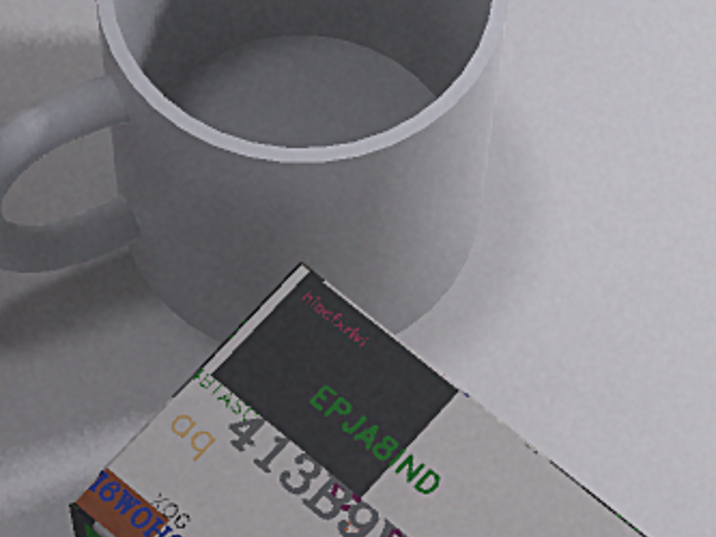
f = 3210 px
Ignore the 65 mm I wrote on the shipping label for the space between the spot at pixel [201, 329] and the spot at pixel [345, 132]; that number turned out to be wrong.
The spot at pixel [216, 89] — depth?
roughly 696 mm
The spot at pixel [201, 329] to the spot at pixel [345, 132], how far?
roughly 55 mm
